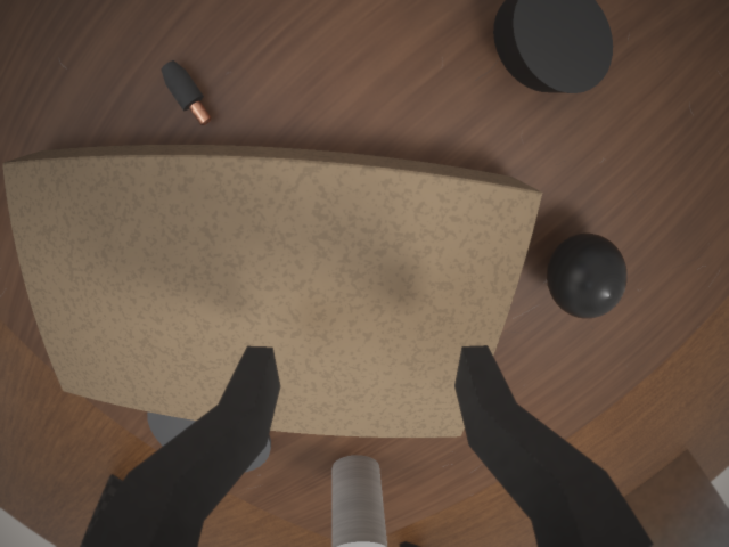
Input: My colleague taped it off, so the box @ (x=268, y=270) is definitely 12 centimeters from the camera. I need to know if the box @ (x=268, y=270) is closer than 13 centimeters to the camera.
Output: yes
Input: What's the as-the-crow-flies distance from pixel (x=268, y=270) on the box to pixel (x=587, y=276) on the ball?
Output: 12 centimeters
